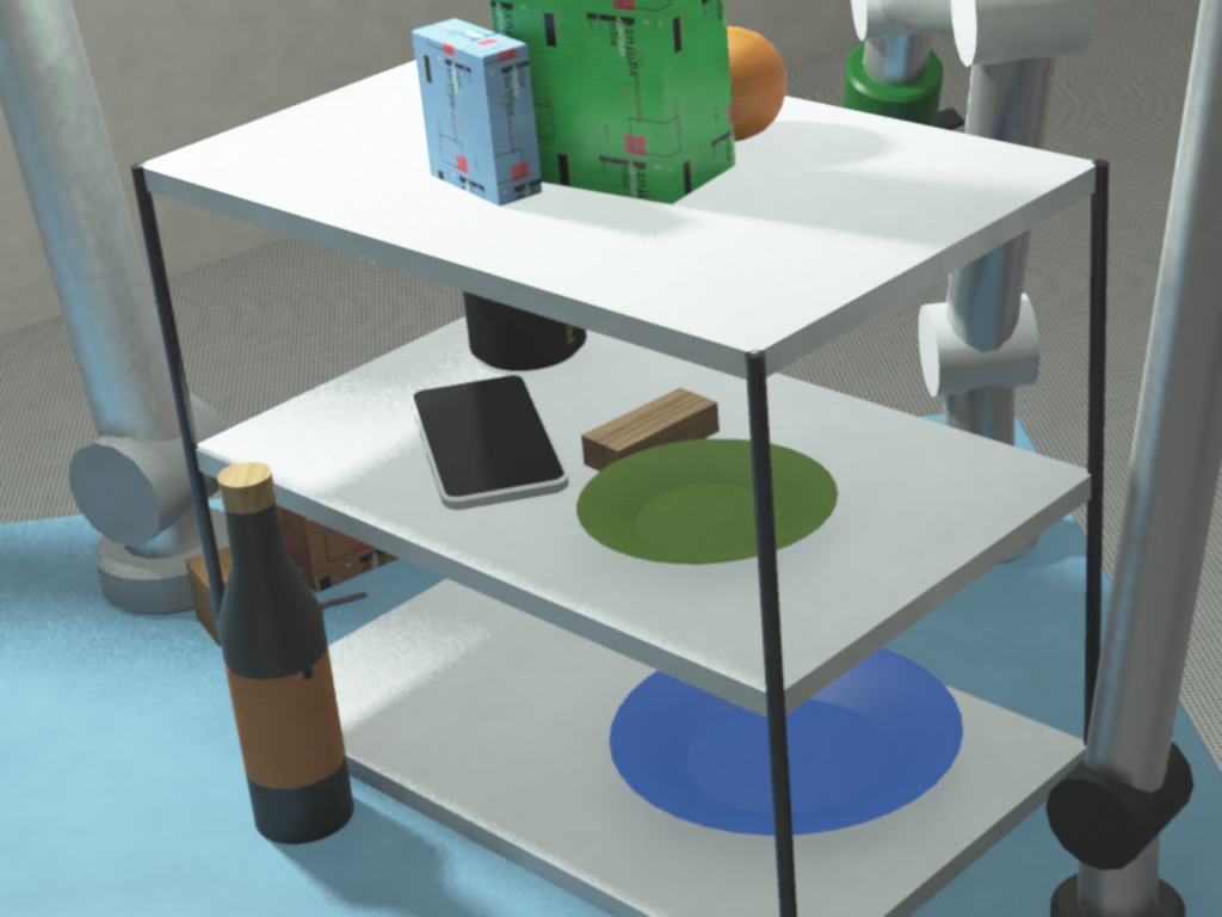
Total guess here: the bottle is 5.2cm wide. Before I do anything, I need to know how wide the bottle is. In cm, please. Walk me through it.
Distance from the camera ≈ 131.4 cm
Edges: (225, 661), (327, 643)
Size in pixels = √((327 − 225)² + (661 − 643)²) = 104 px
Focal length ≈ 2310 px
True size = distance from the camera × size in pixels / focal length = 131.4 × 104 / 2310 = 5.9 cm
